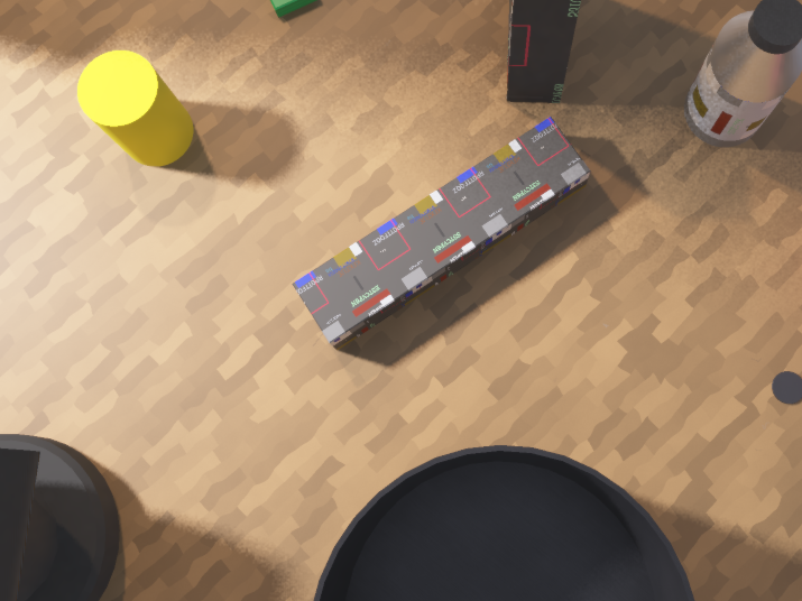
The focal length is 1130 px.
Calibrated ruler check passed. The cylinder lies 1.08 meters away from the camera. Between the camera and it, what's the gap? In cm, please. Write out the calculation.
Distance = 108.0 cm (from the question)
There's nothing to calculate: the depth is 108.0 cm.
